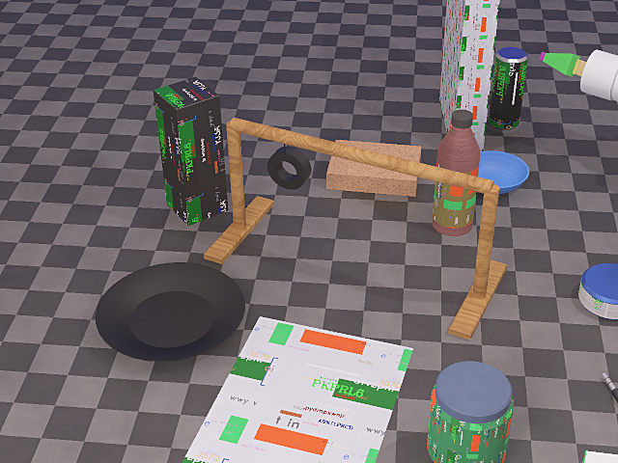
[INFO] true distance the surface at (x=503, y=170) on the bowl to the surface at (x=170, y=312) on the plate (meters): 0.6
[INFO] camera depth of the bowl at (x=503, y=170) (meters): 1.6
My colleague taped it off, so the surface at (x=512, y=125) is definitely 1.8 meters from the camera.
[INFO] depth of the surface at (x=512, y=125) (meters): 1.8
